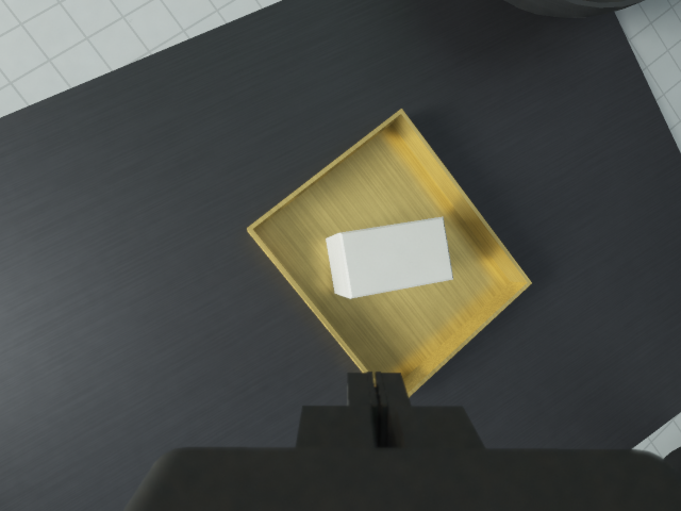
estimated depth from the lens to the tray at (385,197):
28 centimetres.
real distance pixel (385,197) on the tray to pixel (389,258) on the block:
6 centimetres.
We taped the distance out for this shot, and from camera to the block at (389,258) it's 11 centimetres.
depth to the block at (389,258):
11 centimetres.
